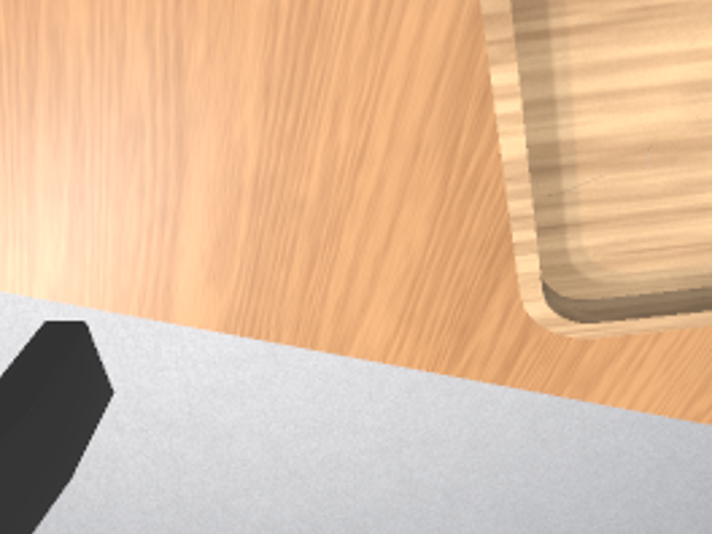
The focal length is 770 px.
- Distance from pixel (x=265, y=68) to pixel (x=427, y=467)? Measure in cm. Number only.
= 138.5
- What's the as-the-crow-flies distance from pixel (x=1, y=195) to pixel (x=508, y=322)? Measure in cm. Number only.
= 15.3
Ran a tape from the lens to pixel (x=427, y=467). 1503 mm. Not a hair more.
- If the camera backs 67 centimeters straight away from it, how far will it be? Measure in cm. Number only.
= 217.3
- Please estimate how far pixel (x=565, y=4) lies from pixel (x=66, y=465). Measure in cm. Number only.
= 13.5
